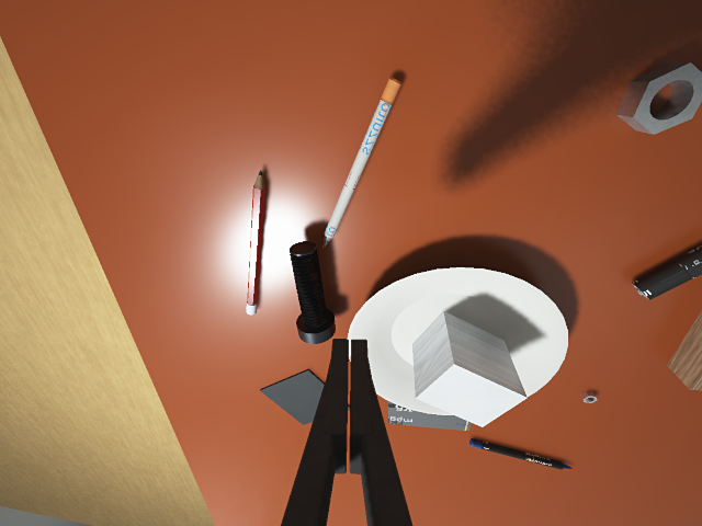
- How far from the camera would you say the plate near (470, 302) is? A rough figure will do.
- Maybe 0.23 m.
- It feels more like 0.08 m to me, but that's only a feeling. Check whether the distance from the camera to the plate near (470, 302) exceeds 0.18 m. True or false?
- True
